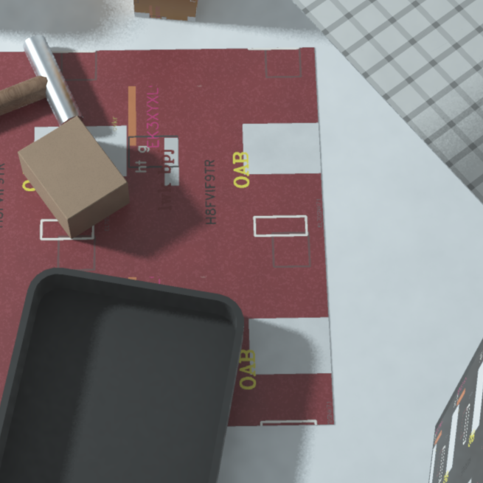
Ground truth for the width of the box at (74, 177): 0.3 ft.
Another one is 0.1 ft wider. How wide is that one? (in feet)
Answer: 0.4
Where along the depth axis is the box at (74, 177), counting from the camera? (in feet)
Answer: 5.7
